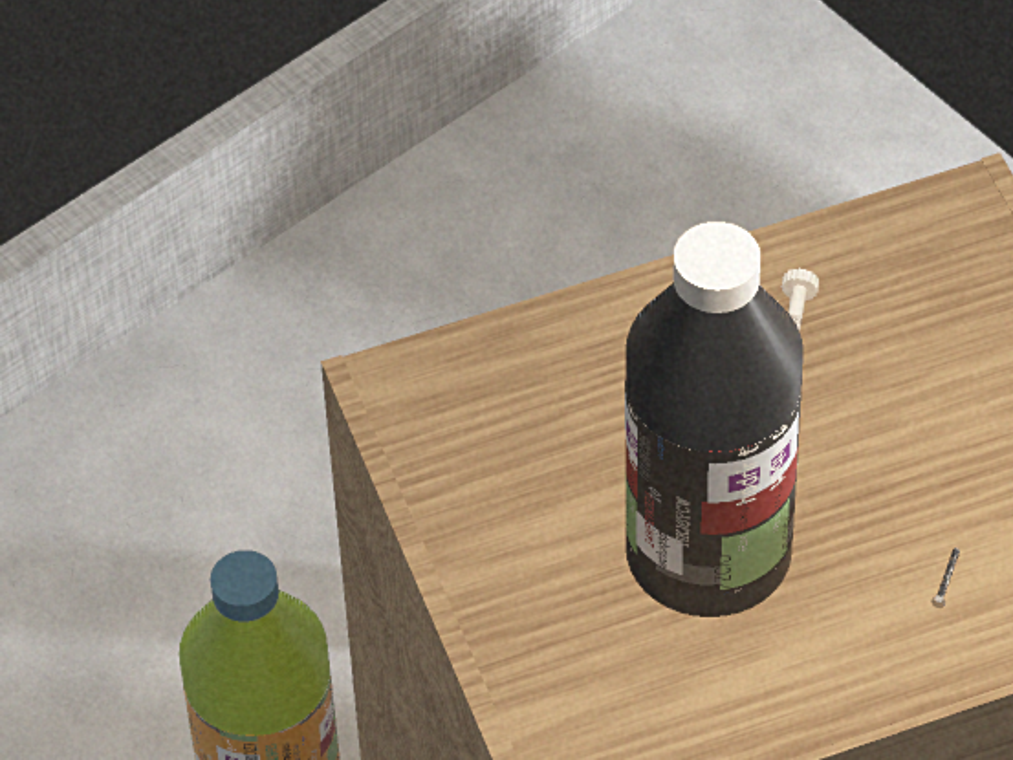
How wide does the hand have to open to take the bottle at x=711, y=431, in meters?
Just about 0.06 m.

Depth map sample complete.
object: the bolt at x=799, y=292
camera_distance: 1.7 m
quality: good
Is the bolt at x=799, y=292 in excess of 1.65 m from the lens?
Yes

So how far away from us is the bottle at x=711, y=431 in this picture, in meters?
1.51 m from the camera.

